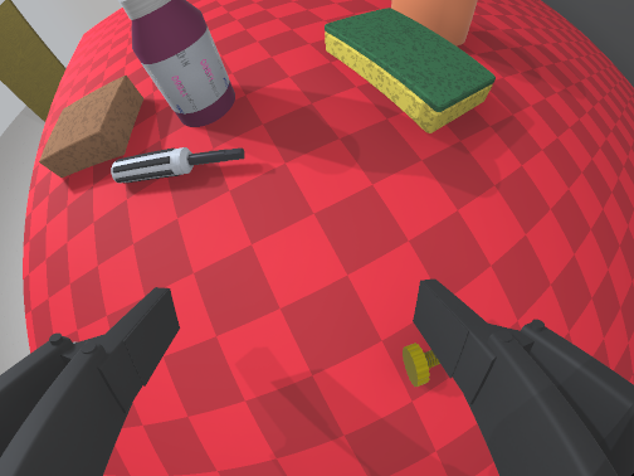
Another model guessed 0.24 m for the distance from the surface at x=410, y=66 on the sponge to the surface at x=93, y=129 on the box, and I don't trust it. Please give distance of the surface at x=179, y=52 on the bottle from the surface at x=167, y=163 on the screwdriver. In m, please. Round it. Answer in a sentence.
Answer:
The 3D distance between the surface at x=179, y=52 on the bottle and the surface at x=167, y=163 on the screwdriver comes to 0.06 m.
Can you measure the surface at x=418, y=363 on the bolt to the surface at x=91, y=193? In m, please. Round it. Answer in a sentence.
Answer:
In the real scene, the surface at x=418, y=363 on the bolt and the surface at x=91, y=193 are separated by 0.24 m, point to point.
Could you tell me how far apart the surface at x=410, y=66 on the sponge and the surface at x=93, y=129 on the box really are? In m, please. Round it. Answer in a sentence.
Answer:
Taking depth into account, the surface at x=410, y=66 on the sponge and the surface at x=93, y=129 on the box are 0.22 m apart.
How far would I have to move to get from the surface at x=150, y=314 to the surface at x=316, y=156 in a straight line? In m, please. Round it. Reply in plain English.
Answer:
Straight-line distance, the surface at x=150, y=314 to the surface at x=316, y=156: 0.11 m.
